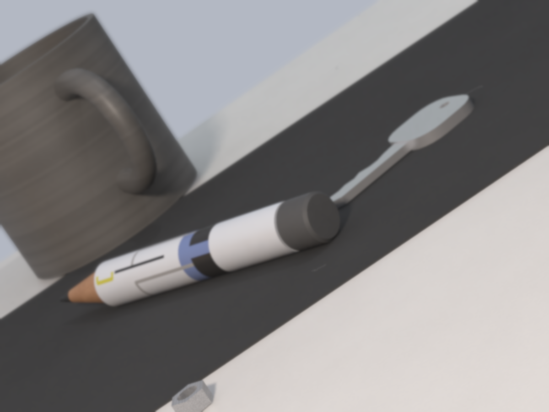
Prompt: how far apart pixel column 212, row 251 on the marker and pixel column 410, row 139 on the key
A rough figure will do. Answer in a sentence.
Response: They're about 7 centimetres apart.

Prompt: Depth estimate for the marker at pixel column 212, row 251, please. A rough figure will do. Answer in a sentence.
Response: It's roughly 50 centimetres from the lens.

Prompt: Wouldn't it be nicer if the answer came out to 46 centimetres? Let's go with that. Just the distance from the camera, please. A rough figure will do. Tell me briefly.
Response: 50 centimetres, roughly.

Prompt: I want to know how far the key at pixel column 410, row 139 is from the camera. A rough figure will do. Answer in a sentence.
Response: The key at pixel column 410, row 139 sits about 51 centimetres away.

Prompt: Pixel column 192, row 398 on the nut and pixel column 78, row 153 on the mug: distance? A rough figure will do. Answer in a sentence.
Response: I'd say 22 centimetres.

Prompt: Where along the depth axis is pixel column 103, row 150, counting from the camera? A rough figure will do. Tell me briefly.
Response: Looks like 62 centimetres.

